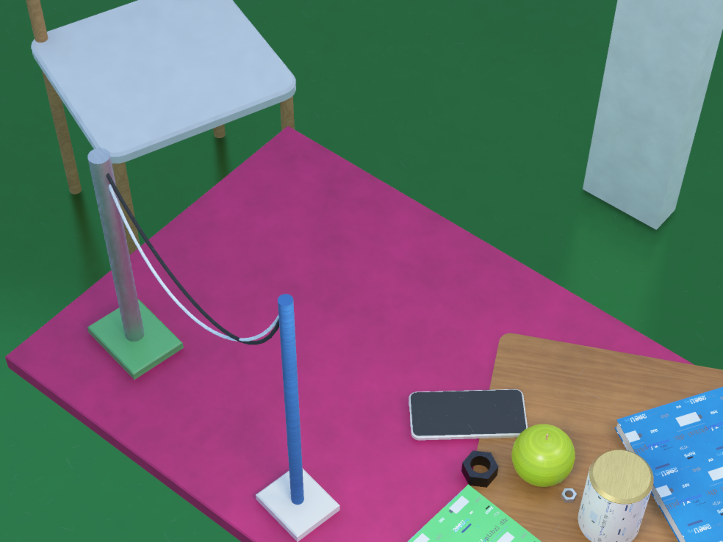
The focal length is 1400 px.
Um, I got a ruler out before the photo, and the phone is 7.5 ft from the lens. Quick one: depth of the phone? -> 7.5 ft
